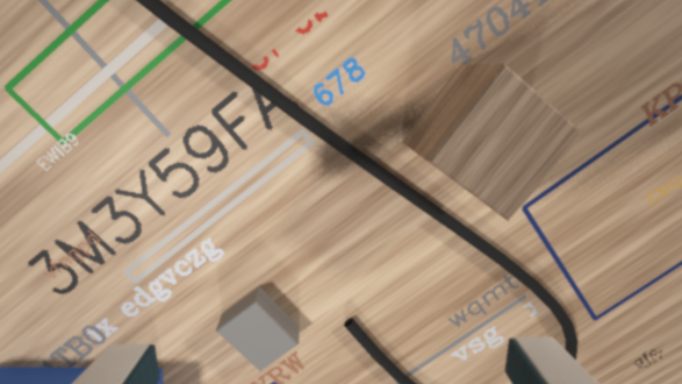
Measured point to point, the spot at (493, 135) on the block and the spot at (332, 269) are 10.8 cm apart.
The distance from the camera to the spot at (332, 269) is 20.8 cm.
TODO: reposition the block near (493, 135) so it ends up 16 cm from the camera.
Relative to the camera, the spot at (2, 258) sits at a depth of 19.1 cm.
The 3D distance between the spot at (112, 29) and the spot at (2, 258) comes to 12.7 cm.
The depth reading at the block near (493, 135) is 14.7 cm.
